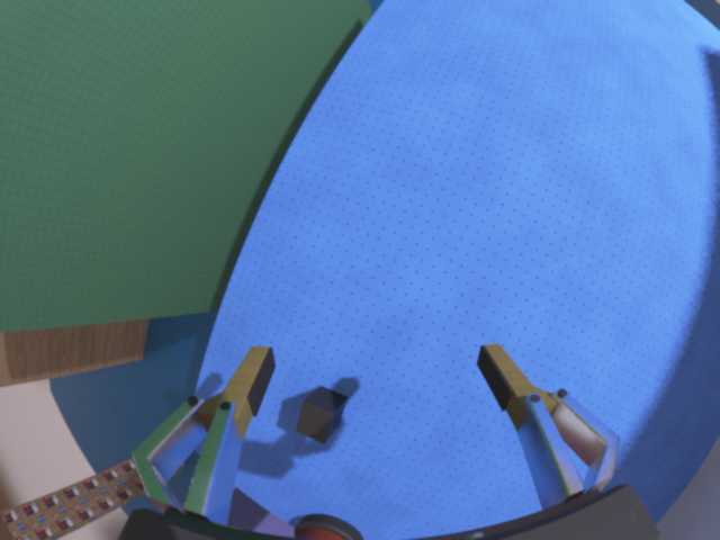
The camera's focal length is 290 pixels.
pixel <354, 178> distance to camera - 26.8 cm
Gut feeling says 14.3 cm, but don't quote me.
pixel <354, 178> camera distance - 26.8 cm
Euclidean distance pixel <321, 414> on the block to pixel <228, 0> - 69.8 cm
